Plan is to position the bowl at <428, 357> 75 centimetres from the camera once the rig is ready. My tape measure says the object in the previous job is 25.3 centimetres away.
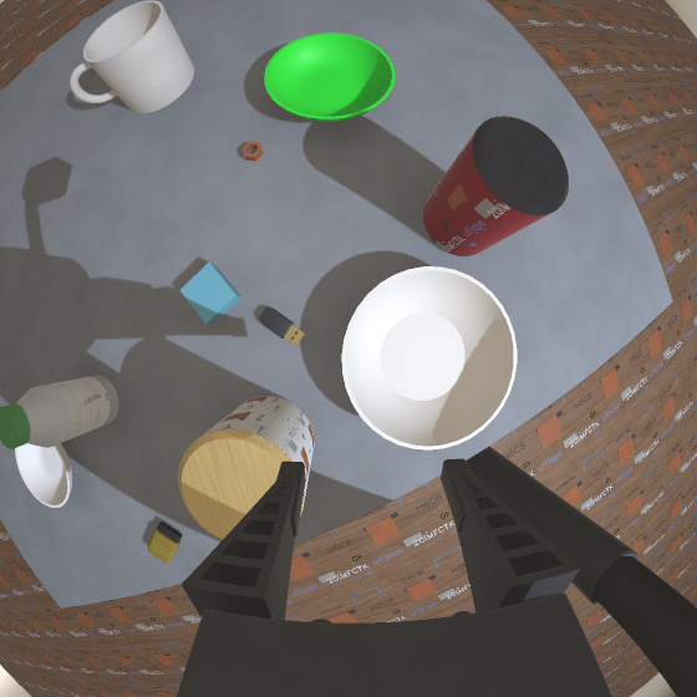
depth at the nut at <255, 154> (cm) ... 26
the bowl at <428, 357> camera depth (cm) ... 27.8
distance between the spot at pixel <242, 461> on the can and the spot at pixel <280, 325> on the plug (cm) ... 12.5
